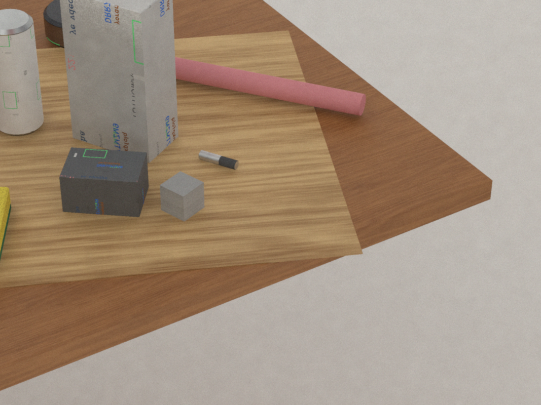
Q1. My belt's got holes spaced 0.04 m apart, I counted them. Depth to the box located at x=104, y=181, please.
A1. 1.44 m.

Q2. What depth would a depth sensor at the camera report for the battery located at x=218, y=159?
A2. It's roughly 1.54 m from the lens.

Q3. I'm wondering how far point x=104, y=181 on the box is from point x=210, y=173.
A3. About 0.13 m.

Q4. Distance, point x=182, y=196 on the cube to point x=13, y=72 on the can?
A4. About 0.25 m apart.

